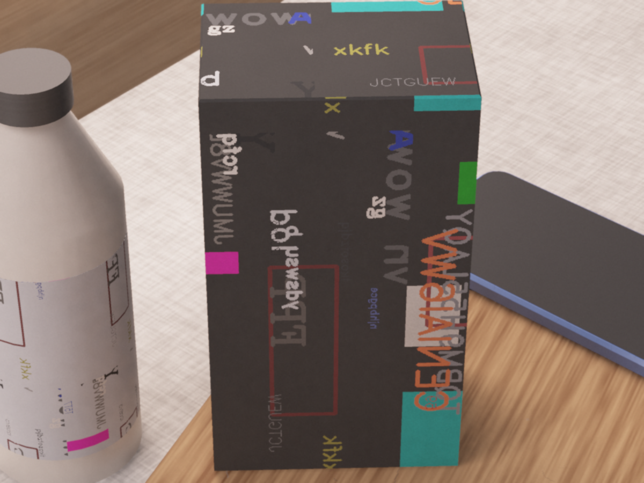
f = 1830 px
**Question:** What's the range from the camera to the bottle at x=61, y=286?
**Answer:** Approx. 0.636 m

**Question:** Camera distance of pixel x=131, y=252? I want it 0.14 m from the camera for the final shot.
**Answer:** Approx. 0.811 m

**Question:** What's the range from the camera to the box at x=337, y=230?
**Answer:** Approx. 0.629 m

